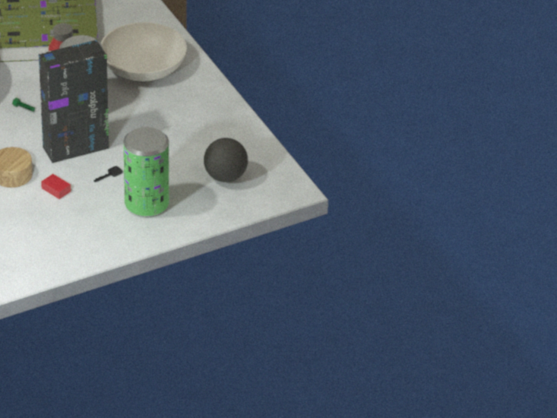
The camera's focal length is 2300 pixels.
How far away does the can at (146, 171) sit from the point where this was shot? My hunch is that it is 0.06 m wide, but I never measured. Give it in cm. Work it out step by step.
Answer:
Actual span ~ 6.5 cm
Edge pixels: (124, 171), (169, 171)
Apparent span = 169 - 124 = 45 px
Distance = focal length * actual span / apparent span = 2300 * 6.5 / 45 = 332.2 cm
